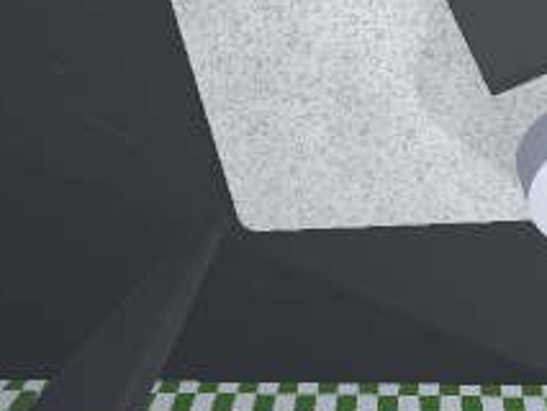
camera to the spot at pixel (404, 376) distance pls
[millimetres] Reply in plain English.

The camera sees the spot at pixel (404, 376) at a depth of 571 millimeters.

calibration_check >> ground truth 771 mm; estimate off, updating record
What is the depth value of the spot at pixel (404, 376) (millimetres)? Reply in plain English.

Measured from the camera, the spot at pixel (404, 376) is 771 millimeters away.

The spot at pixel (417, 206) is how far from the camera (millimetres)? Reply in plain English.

The scene depth at the spot at pixel (417, 206) is 557 millimeters.

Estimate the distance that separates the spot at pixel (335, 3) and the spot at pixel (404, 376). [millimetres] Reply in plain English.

The vector from the spot at pixel (335, 3) to the spot at pixel (404, 376) has a length of 572 millimeters.

